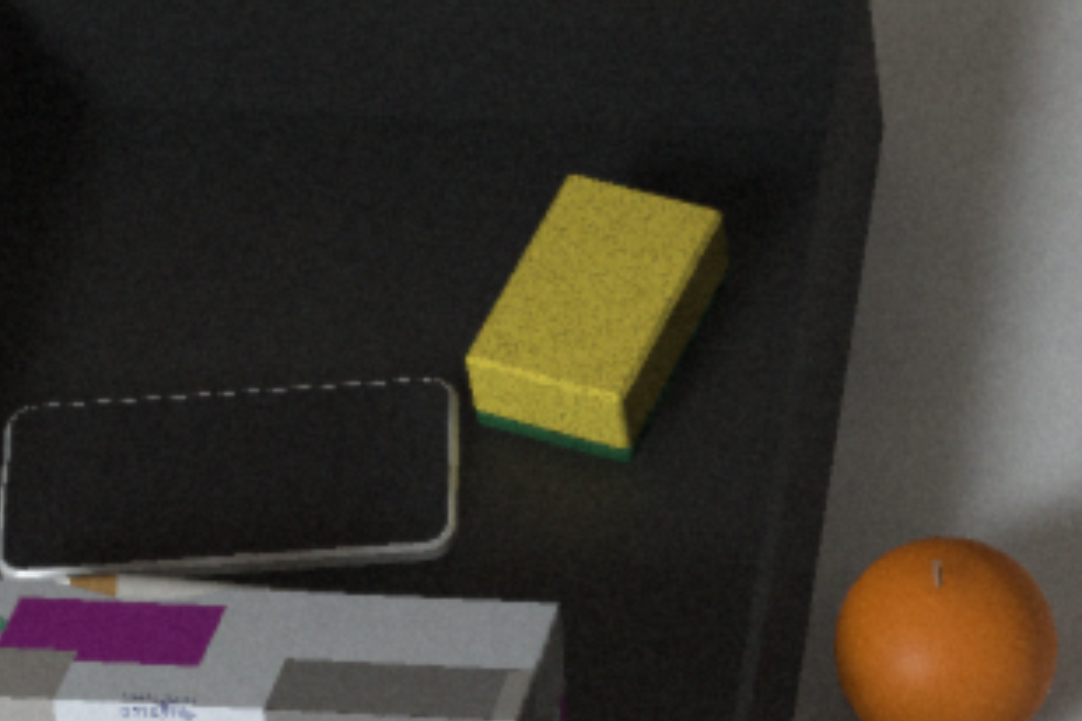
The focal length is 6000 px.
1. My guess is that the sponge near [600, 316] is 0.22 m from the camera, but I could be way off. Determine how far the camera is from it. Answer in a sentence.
Relative to the camera, the sponge near [600, 316] sits at a depth of 1.92 m.
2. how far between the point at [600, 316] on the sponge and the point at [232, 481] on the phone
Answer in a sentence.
Measured in 3D, the distance from the point at [600, 316] on the sponge to the point at [232, 481] on the phone is 0.13 m.
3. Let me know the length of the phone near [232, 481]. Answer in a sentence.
The true length of the phone near [232, 481], not its pixel size, is 0.15 m.
